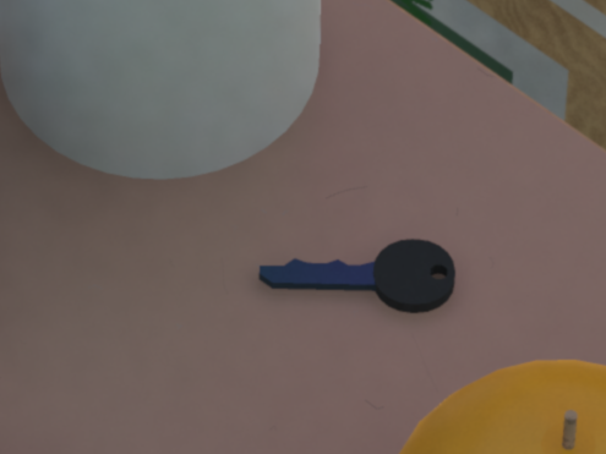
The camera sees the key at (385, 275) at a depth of 115 centimeters.
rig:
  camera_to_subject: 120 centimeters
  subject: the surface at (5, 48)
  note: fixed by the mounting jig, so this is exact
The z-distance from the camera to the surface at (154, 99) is 118 centimeters.
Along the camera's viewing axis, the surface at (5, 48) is 120 centimeters out.
